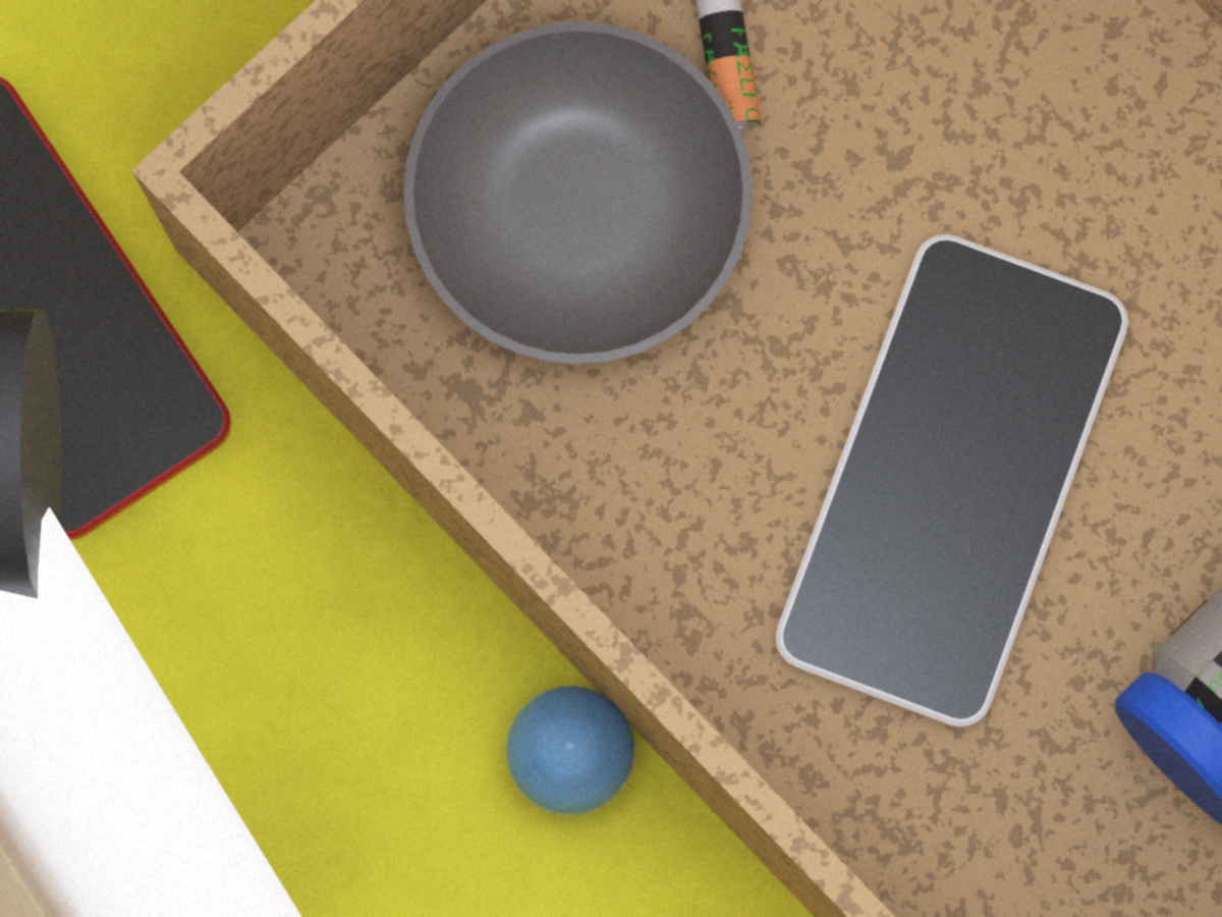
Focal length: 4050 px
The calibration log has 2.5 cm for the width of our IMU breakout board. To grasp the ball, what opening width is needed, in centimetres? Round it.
4 cm
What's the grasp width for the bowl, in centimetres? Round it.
11 cm
